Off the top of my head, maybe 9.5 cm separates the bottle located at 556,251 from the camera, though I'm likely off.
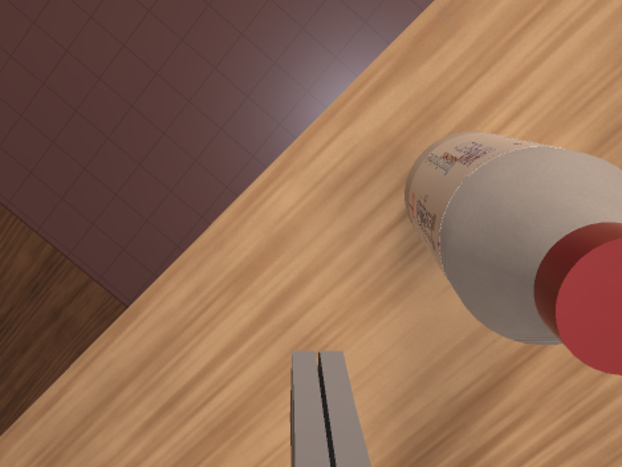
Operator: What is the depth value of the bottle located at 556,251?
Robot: about 12.8 cm
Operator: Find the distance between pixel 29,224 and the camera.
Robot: about 27.1 cm
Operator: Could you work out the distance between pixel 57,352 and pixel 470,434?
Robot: about 111.5 cm
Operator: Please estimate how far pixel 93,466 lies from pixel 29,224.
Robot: about 13.3 cm
